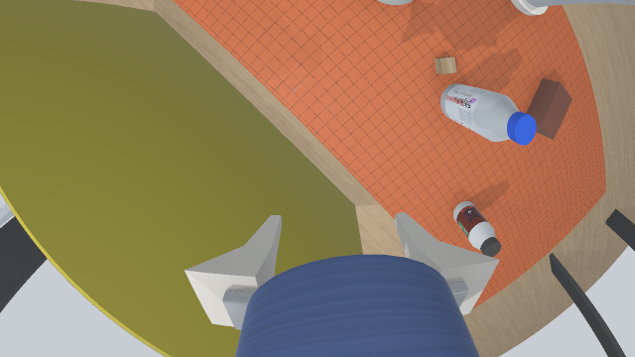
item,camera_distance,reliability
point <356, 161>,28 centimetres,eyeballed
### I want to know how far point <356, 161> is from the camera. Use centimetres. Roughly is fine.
roughly 36 centimetres

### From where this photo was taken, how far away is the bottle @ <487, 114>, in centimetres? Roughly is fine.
roughly 21 centimetres

